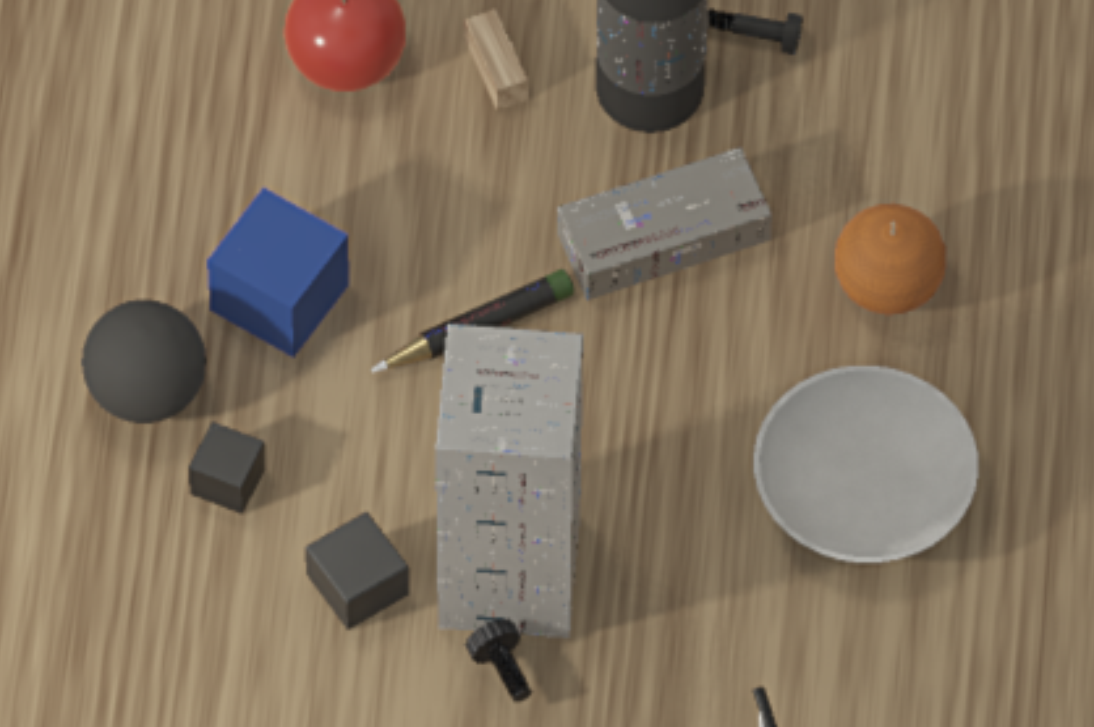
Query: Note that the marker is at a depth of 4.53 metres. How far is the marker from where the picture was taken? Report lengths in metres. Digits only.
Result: 4.53
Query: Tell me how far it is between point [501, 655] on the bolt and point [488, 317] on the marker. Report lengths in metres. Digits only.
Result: 0.21
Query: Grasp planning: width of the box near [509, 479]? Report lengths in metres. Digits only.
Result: 0.07
